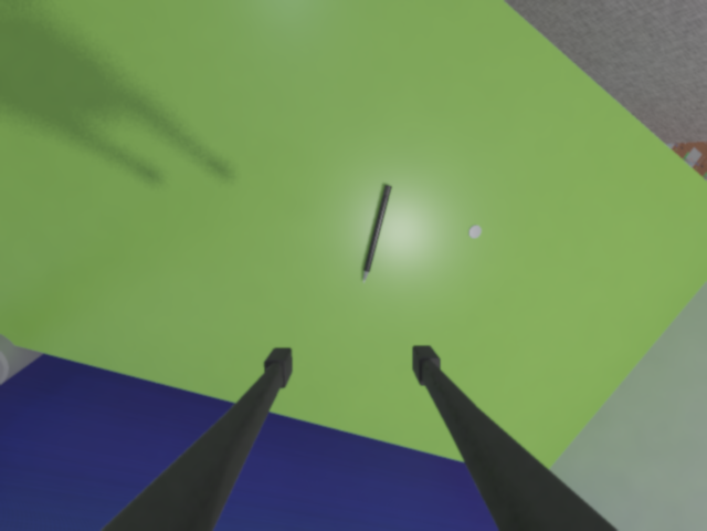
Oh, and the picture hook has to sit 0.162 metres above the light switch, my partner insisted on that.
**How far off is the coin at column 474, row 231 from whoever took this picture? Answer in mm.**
about 448 mm

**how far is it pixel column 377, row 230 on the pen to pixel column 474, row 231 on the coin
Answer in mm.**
about 156 mm

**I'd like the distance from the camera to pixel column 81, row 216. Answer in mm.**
about 357 mm

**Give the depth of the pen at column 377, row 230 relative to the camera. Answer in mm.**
about 413 mm

